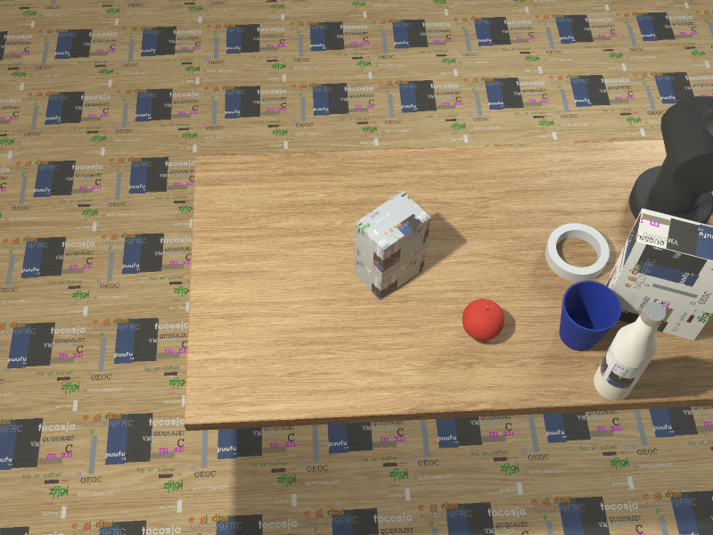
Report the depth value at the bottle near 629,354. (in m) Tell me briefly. The bottle near 629,354 sits about 1.34 meters away.
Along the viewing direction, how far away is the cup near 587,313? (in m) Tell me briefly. About 1.52 meters from the camera.
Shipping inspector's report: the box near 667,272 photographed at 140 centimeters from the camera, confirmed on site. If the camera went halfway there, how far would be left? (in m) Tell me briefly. Going by the figure you gave, it's 0.7 meters.
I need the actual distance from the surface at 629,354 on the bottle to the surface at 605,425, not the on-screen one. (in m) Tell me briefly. 0.88 meters
